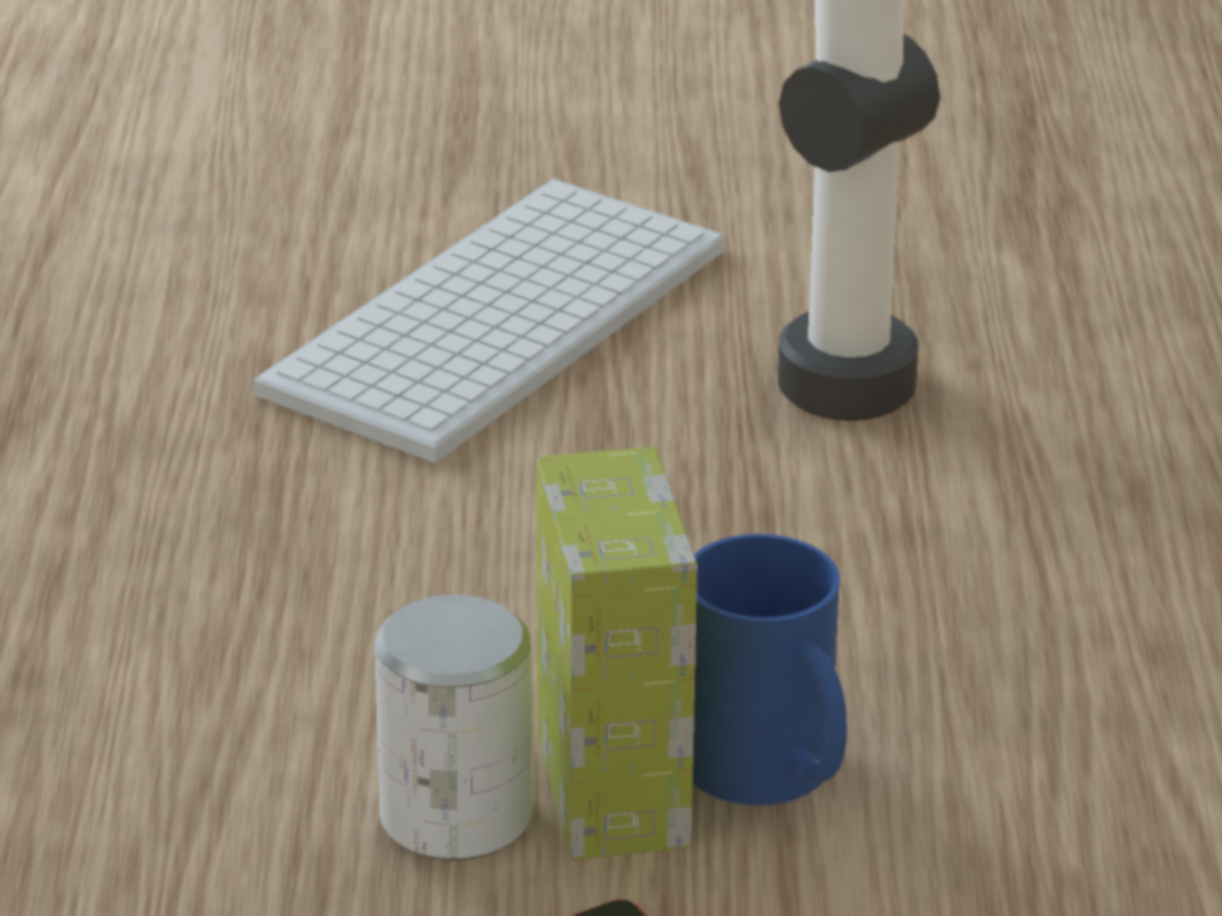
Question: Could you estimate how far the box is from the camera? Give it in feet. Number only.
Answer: 5.8

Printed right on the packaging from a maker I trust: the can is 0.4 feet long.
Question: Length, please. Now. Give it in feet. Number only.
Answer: 0.4

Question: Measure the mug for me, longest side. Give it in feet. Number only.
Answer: 0.4

